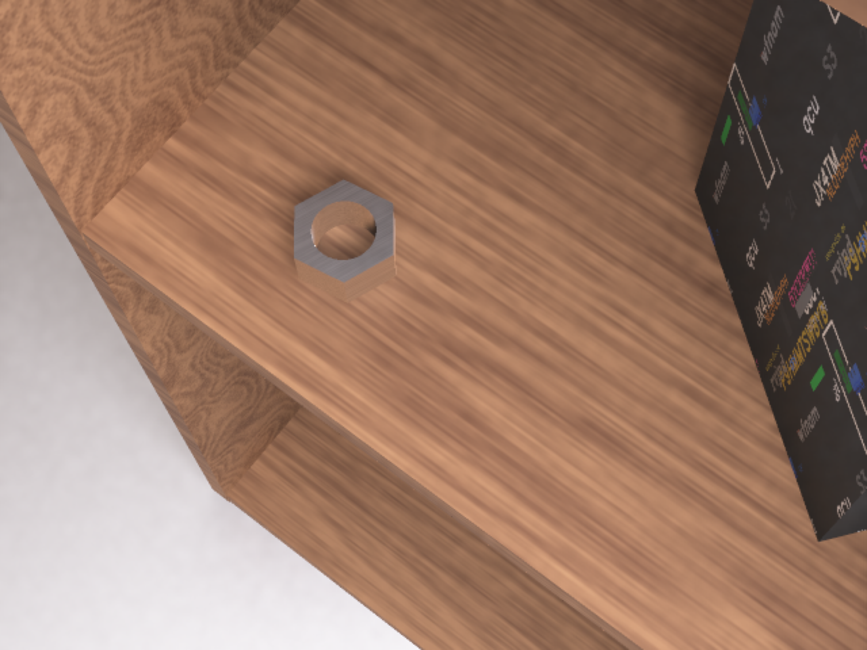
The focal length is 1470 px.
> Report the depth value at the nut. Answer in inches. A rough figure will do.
Approximately 15 inches.
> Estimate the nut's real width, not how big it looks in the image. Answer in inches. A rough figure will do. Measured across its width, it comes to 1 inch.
1 inch
